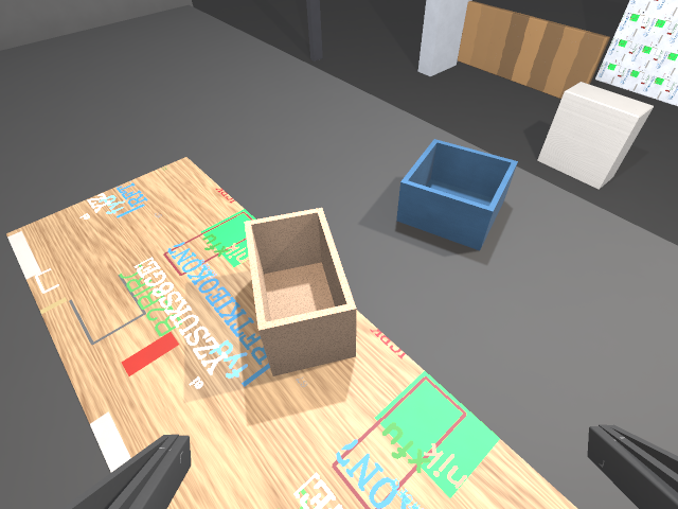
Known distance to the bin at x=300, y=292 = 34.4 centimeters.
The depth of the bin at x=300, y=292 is 34.4 centimeters.
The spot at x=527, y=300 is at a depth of 33.6 centimeters.
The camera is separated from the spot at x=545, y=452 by 25.6 centimeters.
